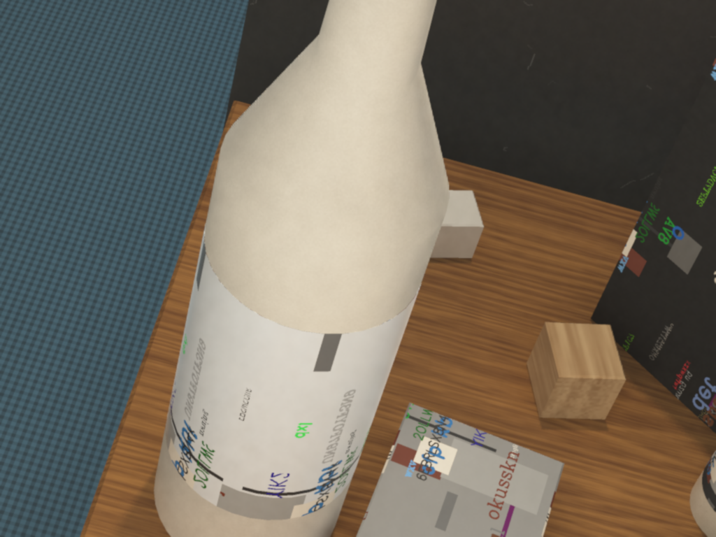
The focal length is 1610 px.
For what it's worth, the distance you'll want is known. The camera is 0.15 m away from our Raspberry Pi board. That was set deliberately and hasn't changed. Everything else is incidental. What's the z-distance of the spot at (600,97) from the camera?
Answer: around 0.872 m
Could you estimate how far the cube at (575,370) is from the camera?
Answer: around 0.696 m
